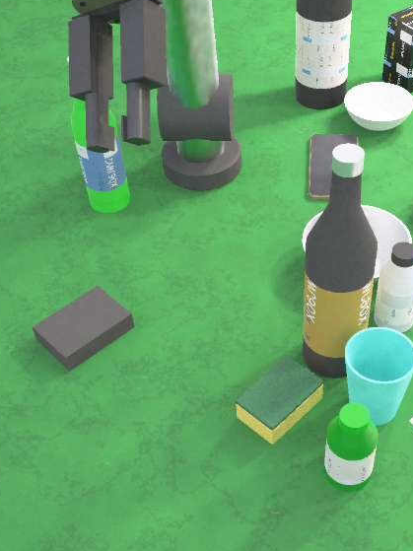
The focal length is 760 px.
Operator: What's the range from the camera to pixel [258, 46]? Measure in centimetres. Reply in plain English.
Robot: 146.4 cm.
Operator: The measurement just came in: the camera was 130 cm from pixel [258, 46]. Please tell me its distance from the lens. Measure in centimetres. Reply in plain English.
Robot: Using the given value, 130 cm.
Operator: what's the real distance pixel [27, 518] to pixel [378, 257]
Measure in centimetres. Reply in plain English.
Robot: Straight line: 49.9 cm.
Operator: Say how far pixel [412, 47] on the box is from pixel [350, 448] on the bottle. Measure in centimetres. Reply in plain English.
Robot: It comes to 68.8 cm.
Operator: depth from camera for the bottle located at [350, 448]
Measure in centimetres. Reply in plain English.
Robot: 66.1 cm.
